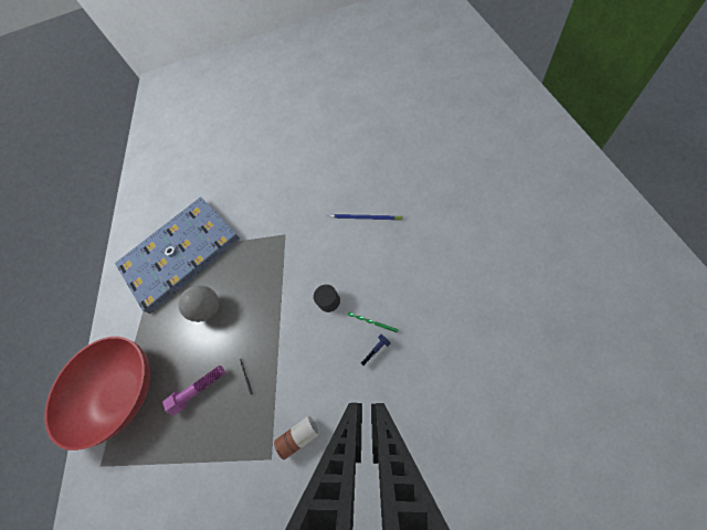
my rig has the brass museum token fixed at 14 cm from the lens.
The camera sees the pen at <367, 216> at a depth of 52 cm.
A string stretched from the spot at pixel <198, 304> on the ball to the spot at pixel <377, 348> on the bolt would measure 27 cm.
